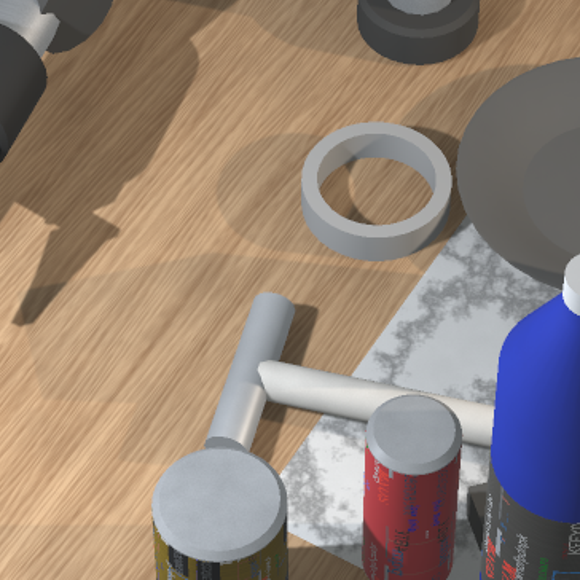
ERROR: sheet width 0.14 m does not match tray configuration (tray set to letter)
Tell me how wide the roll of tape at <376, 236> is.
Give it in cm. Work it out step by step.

Depth ≈ 184.1 cm
Edge pixels: (301, 191), (450, 191)
Span in the image = 450 − 301 = 149 px
Focal length ≈ 2900 px
Physical span = depth × span in the image / focal length = 184.1 × 149 / 2900 = 9.5 cm
